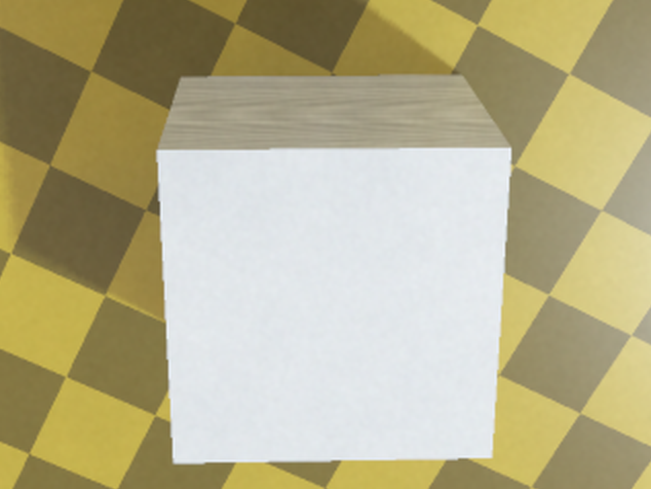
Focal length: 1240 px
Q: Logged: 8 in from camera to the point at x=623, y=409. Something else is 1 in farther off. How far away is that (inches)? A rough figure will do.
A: 9 in.
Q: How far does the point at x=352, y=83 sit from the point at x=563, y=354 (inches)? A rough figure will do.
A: Approximately 2 in.
